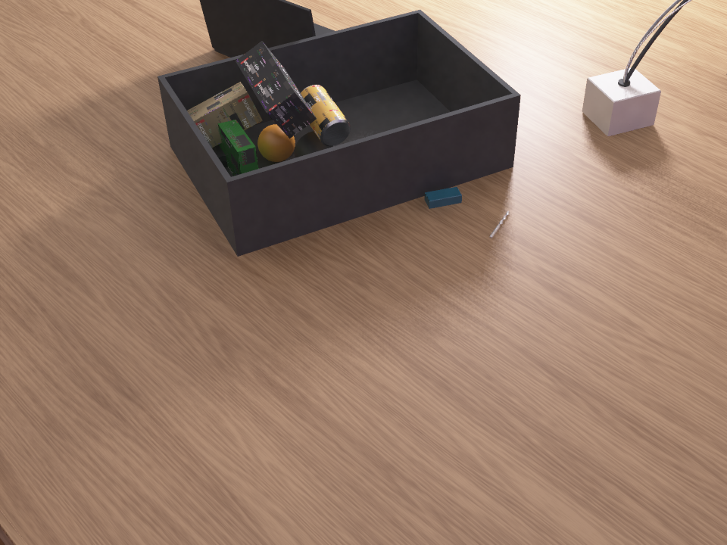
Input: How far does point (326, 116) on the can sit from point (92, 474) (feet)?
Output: 2.7 ft.
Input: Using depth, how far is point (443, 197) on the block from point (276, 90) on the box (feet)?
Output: 1.2 ft.
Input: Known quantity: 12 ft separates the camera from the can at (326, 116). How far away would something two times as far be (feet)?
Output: 24 ft.
